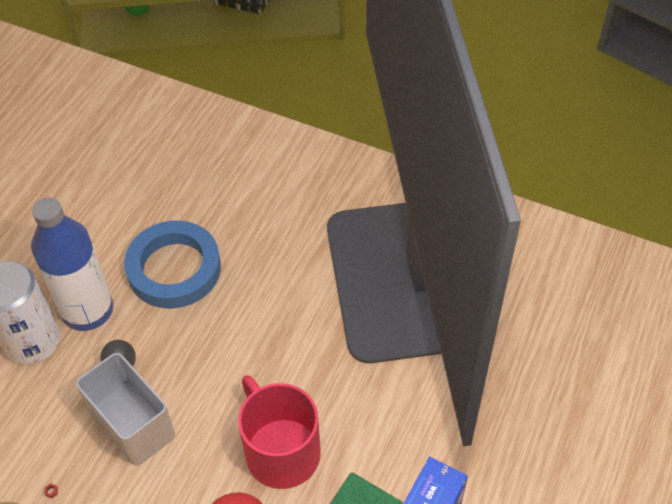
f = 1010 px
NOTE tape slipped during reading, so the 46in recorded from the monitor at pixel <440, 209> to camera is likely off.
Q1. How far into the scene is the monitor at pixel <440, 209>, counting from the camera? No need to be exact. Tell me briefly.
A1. Maybe 36in.

